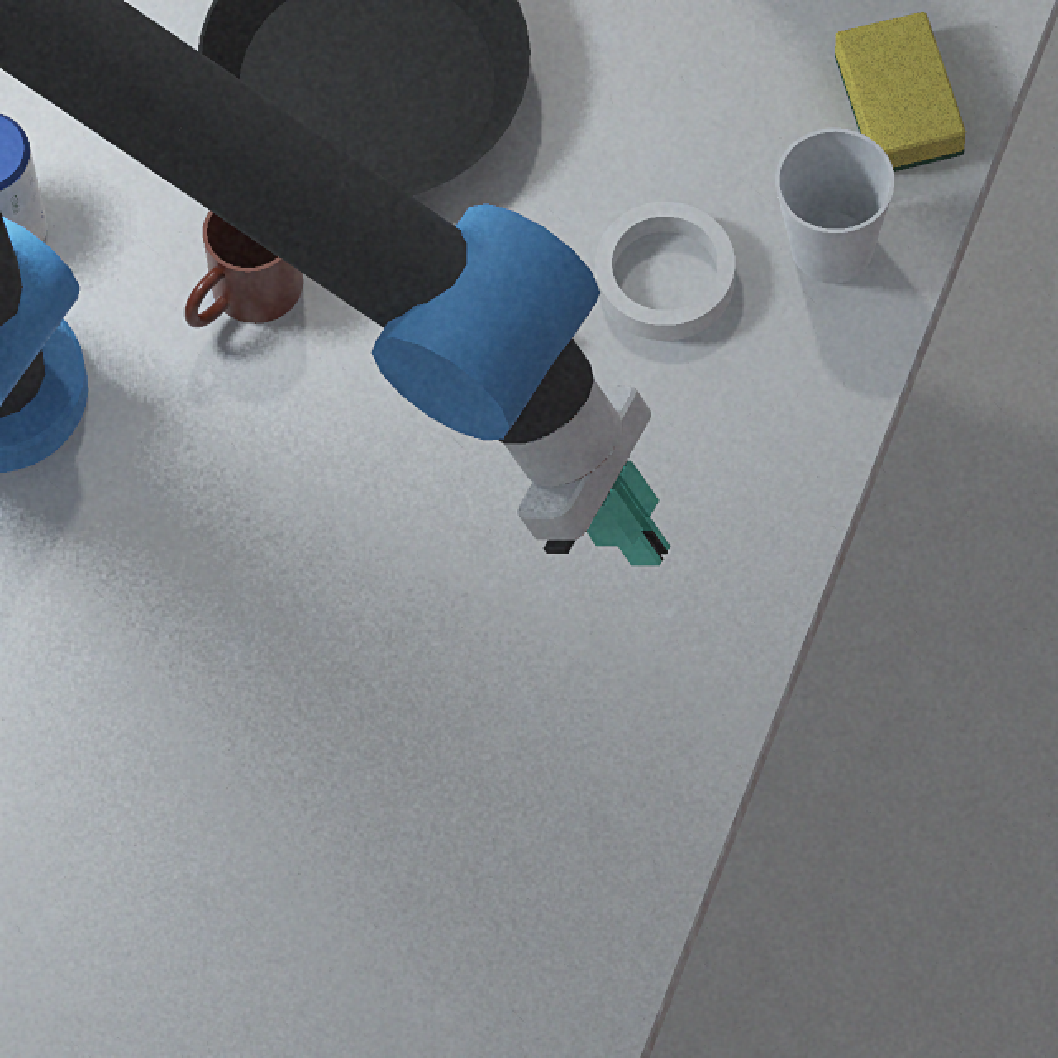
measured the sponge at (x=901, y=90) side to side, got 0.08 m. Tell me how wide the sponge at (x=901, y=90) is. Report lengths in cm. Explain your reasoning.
Real span = 8.0 cm (given)
Answer: 8.0 cm
